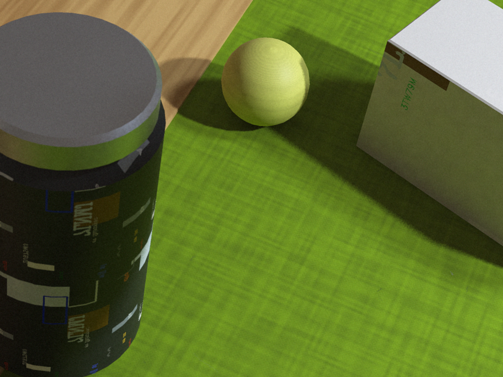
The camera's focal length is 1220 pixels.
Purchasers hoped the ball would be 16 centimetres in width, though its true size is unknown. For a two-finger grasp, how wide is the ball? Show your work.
Distance from the camera ≈ 58.1 cm
Edges: (228, 59), (303, 104)
Apparent size = sqrt((303 - 228)^2 + (104 - 59)^2) = 87 px
Real size = distance from the camera * apparent size / focal length = 58.1 * 87 / 1220 = 4.1 cm
